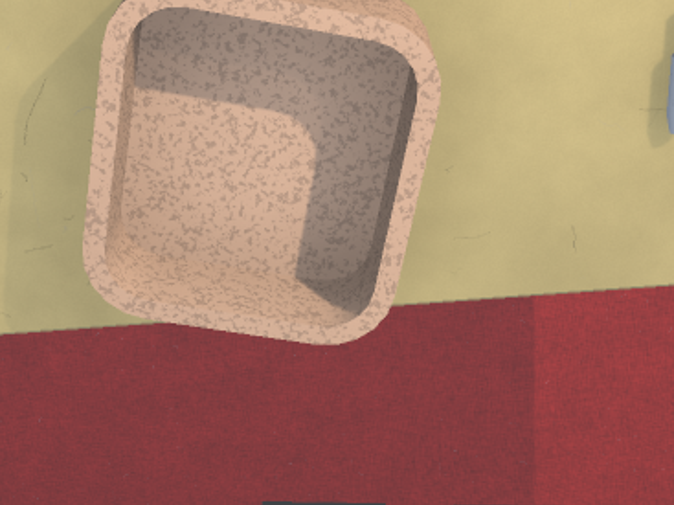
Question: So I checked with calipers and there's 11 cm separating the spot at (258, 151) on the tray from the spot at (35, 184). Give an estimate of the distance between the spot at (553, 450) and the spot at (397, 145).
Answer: about 162 cm

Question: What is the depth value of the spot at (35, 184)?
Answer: about 55 cm

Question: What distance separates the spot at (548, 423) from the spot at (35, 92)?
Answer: about 162 cm

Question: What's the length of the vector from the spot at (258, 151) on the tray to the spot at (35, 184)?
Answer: 11 cm

